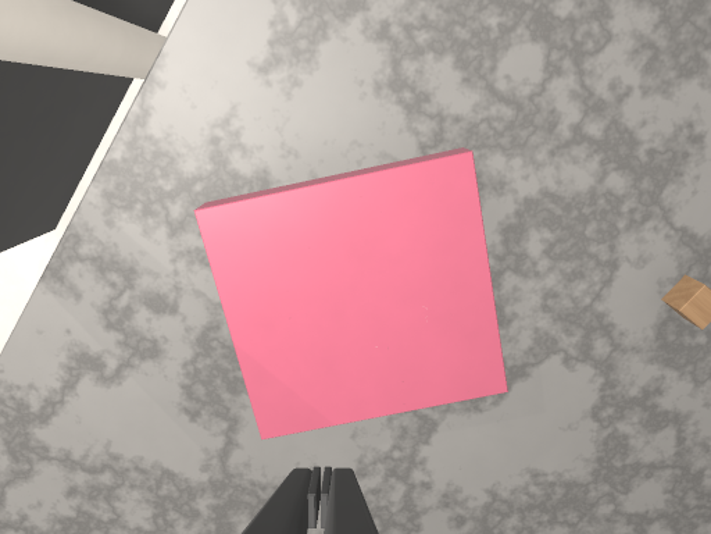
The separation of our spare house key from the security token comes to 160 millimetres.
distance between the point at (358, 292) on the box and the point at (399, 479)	211 millimetres
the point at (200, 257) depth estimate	471 millimetres
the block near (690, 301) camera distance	458 millimetres
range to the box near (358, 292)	442 millimetres
